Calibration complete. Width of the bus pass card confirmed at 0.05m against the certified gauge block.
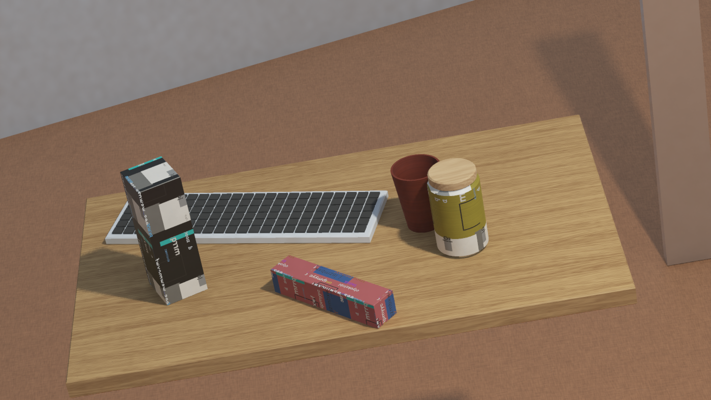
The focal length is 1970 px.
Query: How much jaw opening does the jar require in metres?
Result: I'd estimate 0.08m.
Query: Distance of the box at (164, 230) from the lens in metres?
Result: It's roughly 2.88m from the lens.
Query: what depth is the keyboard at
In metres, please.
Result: Roughly 3.07m.
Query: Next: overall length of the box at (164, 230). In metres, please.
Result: 0.21m.
